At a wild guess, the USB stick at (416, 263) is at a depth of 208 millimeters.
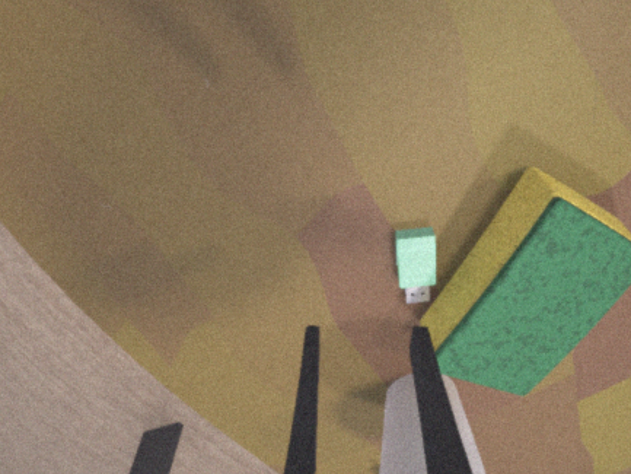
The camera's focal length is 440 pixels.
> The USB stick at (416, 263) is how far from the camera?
205 millimeters
